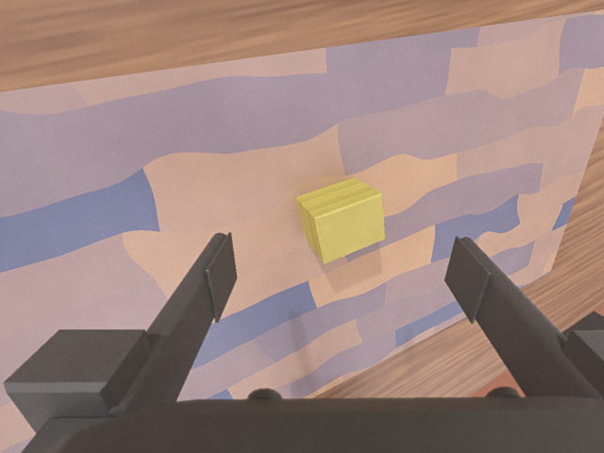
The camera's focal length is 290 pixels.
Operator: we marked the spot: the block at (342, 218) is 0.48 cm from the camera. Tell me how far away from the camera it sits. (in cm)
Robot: About 16.2 cm, going by the photo. Is 0.48 cm a typo?
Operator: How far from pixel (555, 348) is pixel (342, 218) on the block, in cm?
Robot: My estimate is 11.4 cm.
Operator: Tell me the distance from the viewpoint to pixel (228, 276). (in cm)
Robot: I'd say 10.6 cm.
